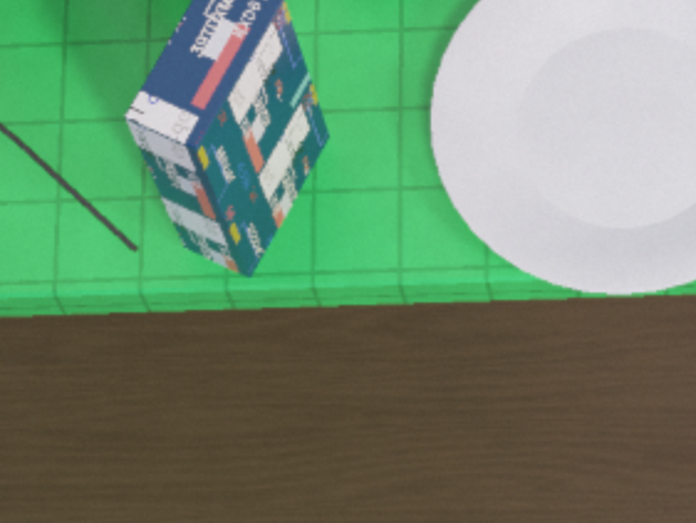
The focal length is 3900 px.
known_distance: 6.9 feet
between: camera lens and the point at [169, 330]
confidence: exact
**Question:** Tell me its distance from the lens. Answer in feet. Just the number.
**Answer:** 6.9

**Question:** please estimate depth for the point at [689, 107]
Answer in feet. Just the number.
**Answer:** 4.6

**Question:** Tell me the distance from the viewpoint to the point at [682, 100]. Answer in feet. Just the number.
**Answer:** 4.6

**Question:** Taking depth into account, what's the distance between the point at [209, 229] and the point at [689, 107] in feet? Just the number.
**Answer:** 0.6

